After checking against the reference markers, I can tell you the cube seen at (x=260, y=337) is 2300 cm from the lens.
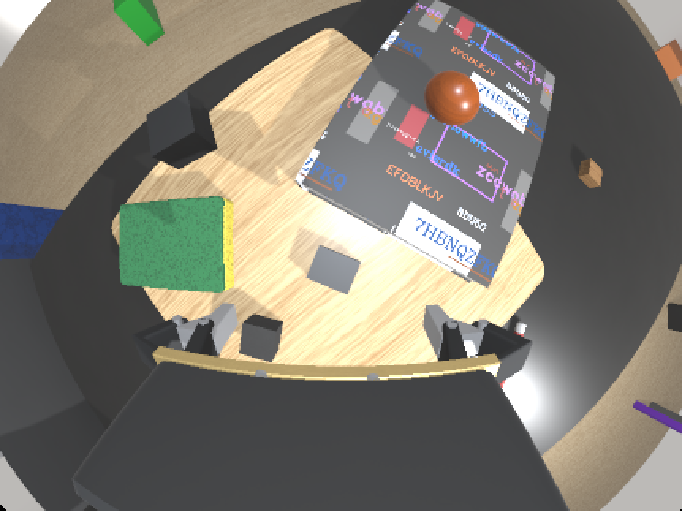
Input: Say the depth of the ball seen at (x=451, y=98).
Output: 13.7 cm.
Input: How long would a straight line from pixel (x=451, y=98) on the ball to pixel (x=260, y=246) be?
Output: 17.4 cm.
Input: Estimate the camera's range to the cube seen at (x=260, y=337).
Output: About 18.4 cm, going by the photo. Is 2300 cm a typo?
